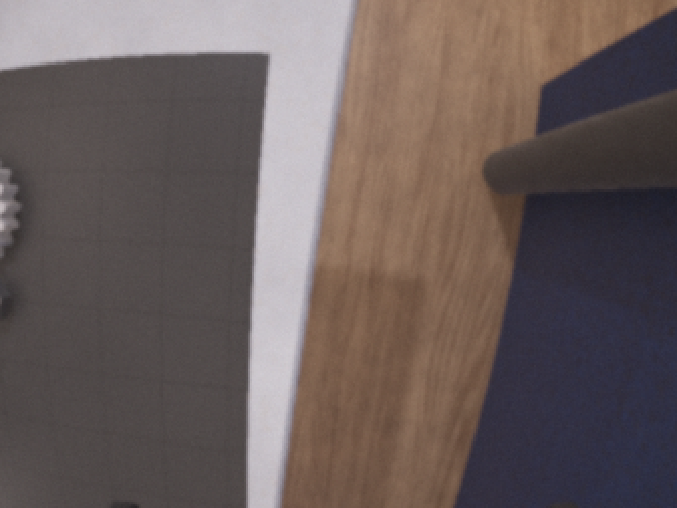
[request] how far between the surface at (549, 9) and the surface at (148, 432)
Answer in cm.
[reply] 109.7 centimetres
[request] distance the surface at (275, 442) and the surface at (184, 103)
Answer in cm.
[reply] My estimate is 15.1 centimetres.
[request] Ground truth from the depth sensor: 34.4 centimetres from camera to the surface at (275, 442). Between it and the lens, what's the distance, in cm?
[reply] 34.4 centimetres.
